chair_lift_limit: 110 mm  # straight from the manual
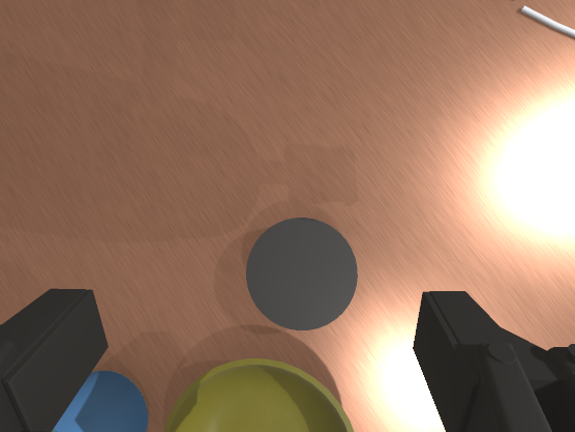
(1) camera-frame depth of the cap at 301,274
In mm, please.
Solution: 179 mm
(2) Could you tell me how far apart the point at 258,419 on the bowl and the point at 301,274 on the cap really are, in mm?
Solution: 87 mm
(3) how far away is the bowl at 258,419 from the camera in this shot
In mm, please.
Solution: 194 mm
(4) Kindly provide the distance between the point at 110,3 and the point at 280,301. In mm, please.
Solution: 215 mm
